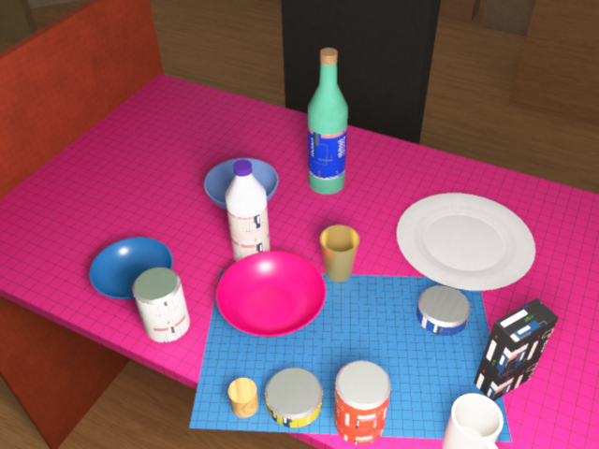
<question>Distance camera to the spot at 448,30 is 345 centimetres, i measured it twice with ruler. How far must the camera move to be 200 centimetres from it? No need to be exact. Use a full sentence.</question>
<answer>That would be 145 centimetres.</answer>
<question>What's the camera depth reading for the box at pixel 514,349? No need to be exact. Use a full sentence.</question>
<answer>The z-distance from the camera to the box at pixel 514,349 is 81 centimetres.</answer>
